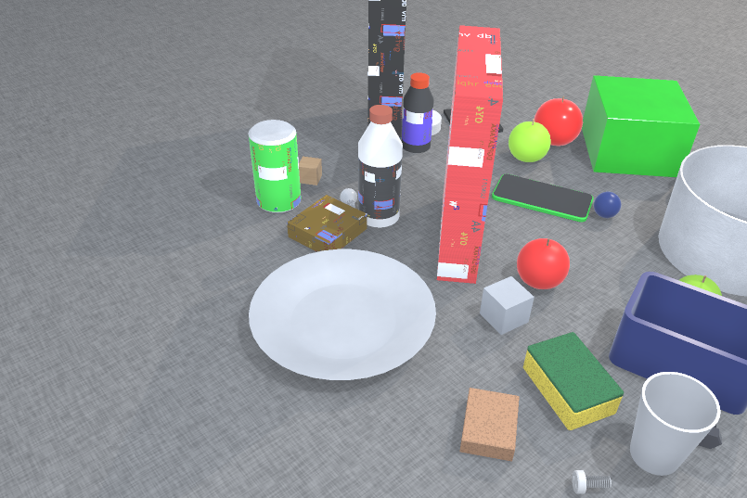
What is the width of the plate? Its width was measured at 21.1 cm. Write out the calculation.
Actual size = 21.1 cm, as given
No estimate is needed, so the answer is 21.1 cm.
